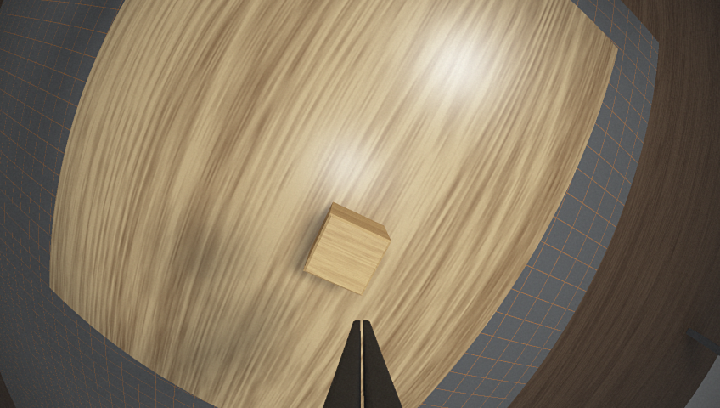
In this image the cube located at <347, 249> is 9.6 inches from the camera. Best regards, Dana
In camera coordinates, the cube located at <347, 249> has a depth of 9.6 inches.
